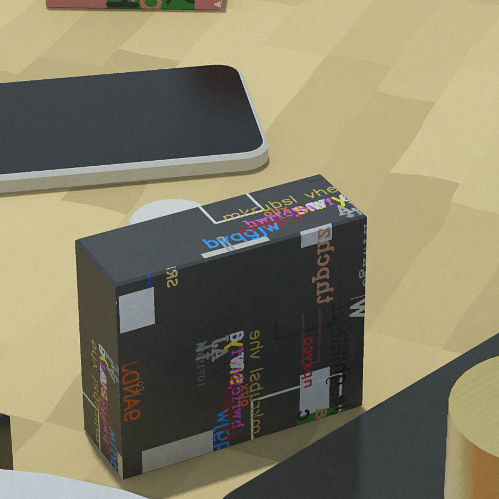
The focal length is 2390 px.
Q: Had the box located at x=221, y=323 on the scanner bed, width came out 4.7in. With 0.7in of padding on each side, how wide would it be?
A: 6.1in
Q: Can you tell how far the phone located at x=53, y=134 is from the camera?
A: Approximately 46.7in
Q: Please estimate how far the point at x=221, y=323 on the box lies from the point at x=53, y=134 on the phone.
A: Approximately 10.5in
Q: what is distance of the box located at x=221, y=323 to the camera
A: Approximately 37.2in
